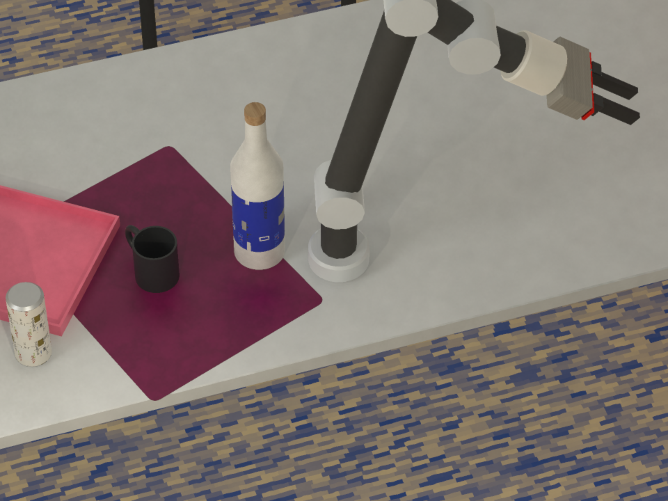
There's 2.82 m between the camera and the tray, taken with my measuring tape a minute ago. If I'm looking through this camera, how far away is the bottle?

2.71 m

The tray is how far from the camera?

2.82 m

